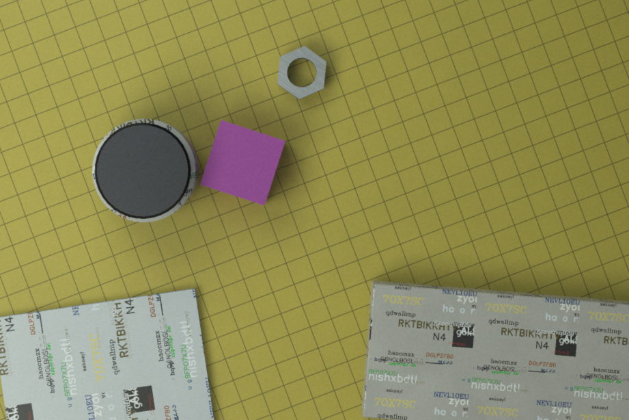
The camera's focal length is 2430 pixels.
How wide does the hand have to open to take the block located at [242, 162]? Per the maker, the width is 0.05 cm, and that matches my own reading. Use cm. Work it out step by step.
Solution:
0.05 cm can't be right, so I'll go by the picture.
Distance ~ 197.1 cm
Endpoints: (210, 152), (274, 172)
Size in the image = sqrt((274 - 210)**2 + (172 - 152)**2) = 67 px
True size = distance * size in the image / focal length = 197.1 * 67 / 2430 = 5.4 cm
